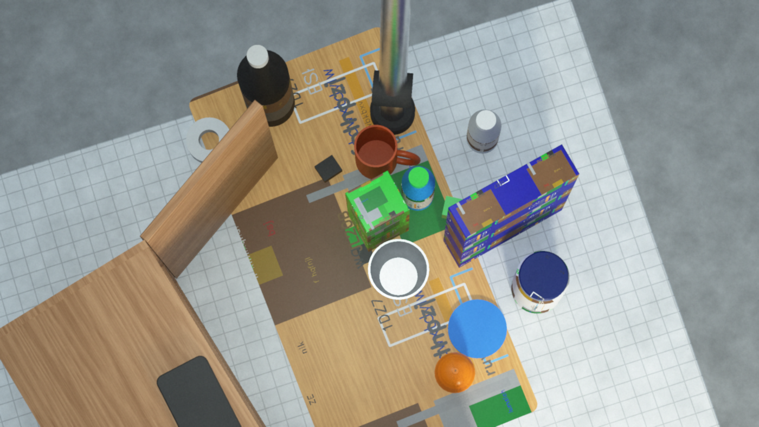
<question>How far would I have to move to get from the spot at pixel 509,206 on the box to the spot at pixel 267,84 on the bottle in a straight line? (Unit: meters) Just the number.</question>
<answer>0.4</answer>
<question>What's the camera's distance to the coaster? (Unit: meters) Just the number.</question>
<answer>3</answer>
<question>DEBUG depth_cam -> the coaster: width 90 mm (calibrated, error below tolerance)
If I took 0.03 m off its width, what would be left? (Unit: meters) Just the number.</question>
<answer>0.06</answer>
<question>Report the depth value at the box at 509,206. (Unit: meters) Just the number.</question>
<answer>2.75</answer>
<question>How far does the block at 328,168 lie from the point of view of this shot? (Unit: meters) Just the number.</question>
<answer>3.05</answer>
